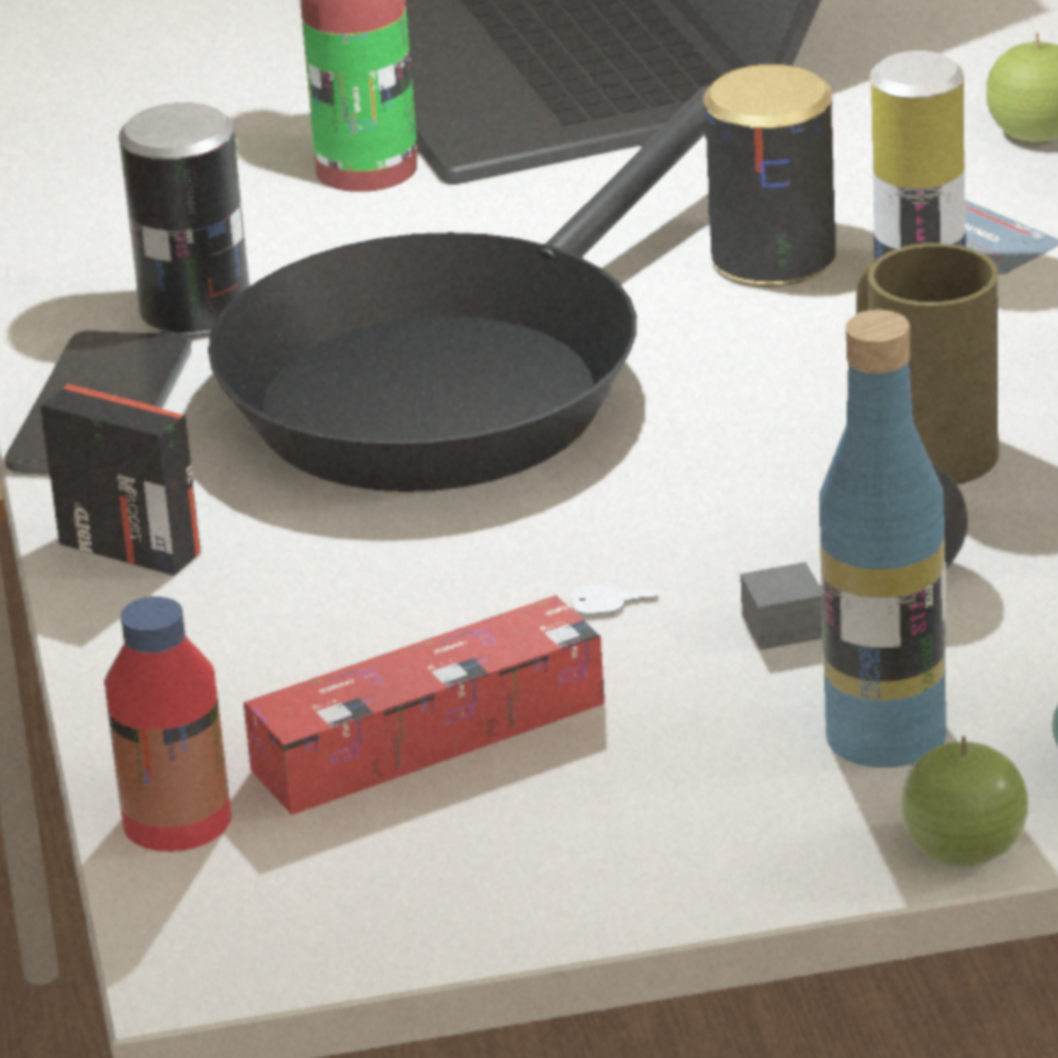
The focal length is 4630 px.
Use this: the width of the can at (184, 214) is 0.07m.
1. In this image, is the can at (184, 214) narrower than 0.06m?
No.
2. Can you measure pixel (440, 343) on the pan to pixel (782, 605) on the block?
0.41m.
